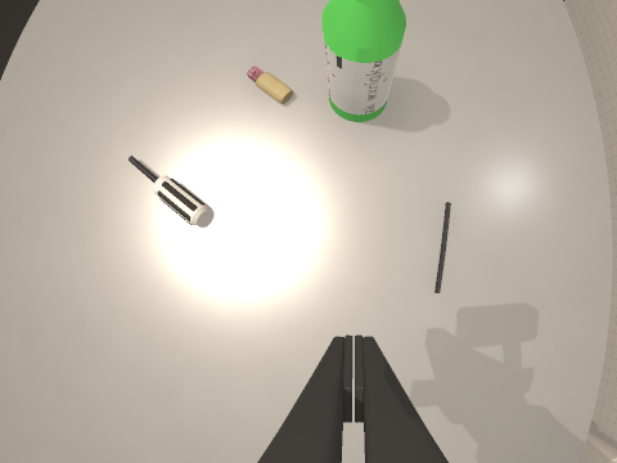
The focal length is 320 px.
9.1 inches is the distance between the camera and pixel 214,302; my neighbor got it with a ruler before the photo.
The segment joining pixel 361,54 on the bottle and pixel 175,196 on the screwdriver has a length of 6.3 inches.
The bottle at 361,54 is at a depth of 5.8 inches.
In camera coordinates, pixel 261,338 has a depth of 8.8 inches.
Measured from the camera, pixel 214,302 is 9.1 inches away.
